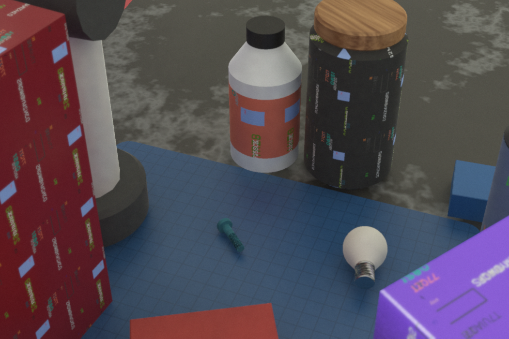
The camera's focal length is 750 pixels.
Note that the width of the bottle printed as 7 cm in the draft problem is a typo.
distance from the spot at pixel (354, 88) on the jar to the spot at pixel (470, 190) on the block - 12 cm
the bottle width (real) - 6 cm
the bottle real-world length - 13 cm
